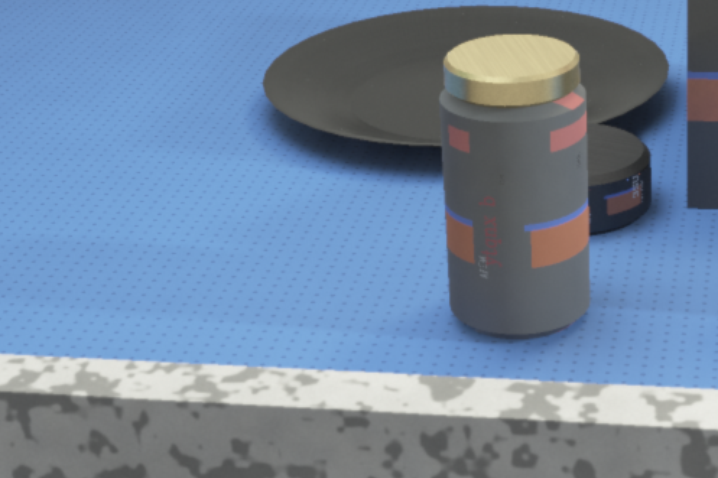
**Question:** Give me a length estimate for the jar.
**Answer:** 14 cm.

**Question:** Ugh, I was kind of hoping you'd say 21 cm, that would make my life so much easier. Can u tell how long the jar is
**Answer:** 14 cm.

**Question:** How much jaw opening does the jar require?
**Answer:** 7 cm.

